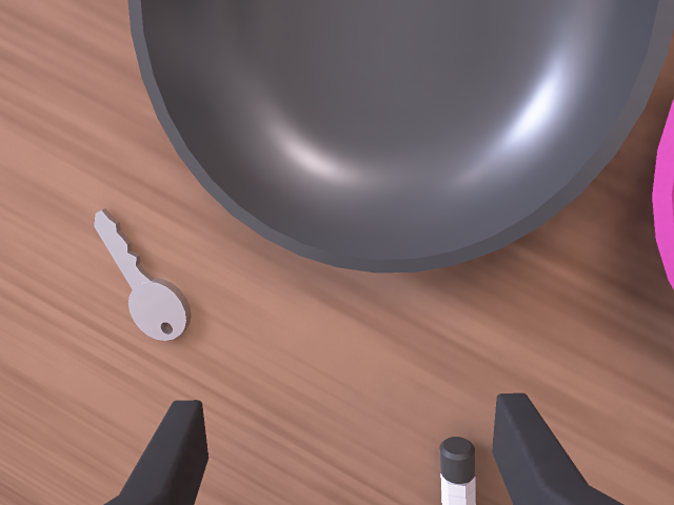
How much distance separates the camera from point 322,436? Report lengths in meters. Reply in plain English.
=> The camera sees point 322,436 at a depth of 0.167 m.
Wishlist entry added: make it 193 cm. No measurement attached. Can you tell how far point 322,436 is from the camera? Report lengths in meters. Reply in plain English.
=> The camera sees point 322,436 at a depth of 0.167 m.
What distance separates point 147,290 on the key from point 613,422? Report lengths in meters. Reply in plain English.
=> Taking depth into account, point 147,290 on the key and point 613,422 are 0.129 m apart.
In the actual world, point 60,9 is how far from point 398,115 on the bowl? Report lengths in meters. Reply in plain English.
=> Taking depth into account, point 398,115 on the bowl and point 60,9 are 0.091 m apart.
